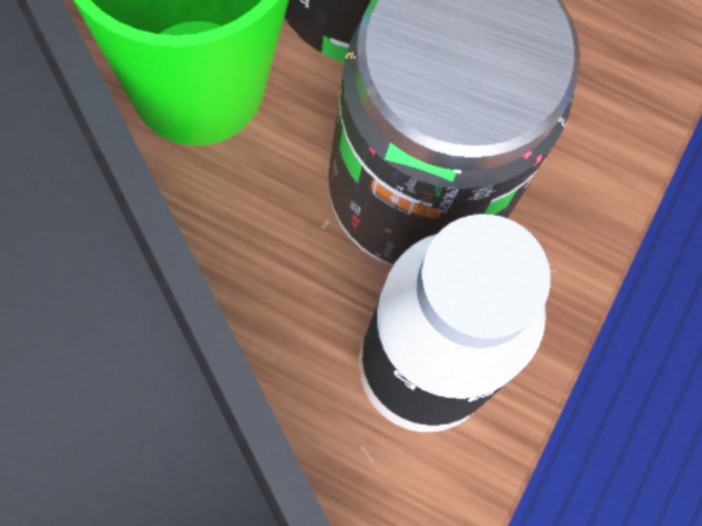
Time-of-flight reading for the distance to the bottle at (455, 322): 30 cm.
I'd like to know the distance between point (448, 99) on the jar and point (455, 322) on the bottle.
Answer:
about 5.8 cm
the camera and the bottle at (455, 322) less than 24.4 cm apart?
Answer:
no
